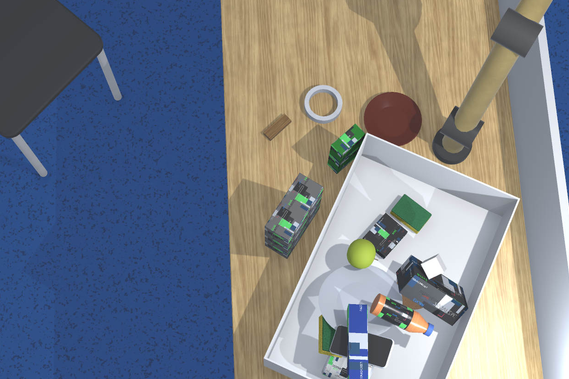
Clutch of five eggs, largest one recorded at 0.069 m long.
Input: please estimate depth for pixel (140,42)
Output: 3.63 m.
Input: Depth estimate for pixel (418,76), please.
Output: 2.64 m.
